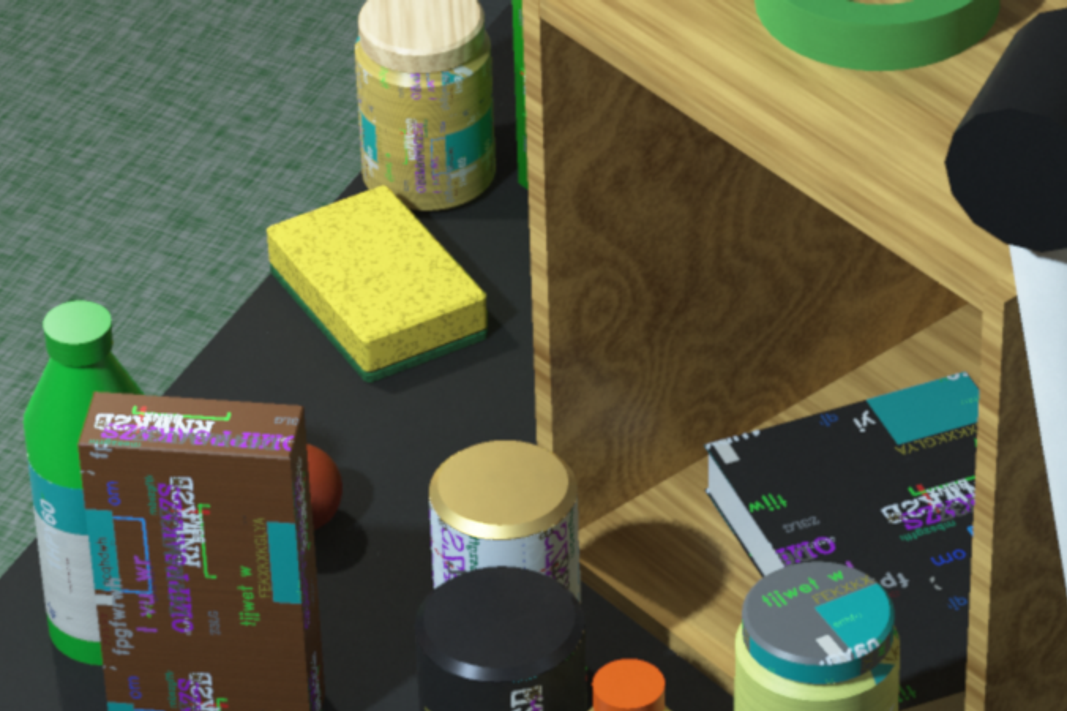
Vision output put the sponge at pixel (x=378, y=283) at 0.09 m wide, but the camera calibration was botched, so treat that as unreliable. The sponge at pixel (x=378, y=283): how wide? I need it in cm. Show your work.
Depth ≈ 242.0 cm
Edge pixels: (322, 330), (431, 236)
Size in pixels = √((431 − 322)² + (330 − 236)²) = 144 px
Focal length ≈ 4840 px
Physical size = depth × size in pixels ÷ focal length = 242.0 × 144 ÷ 4840 = 7.2 cm
